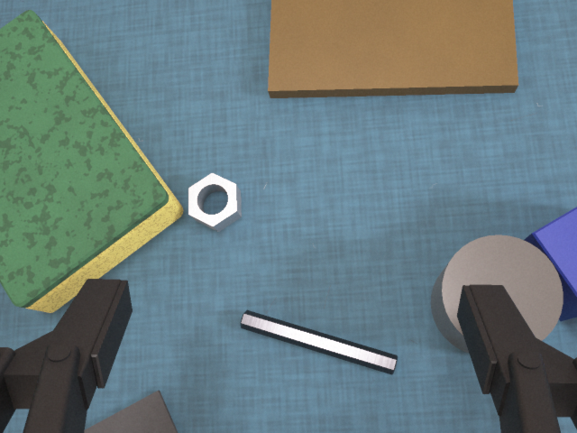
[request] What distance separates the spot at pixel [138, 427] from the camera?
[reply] about 0.234 metres
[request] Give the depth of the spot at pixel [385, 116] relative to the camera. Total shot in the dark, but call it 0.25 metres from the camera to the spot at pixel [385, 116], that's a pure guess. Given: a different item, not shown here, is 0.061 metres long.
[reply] about 0.256 metres
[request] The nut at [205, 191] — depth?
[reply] about 0.251 metres
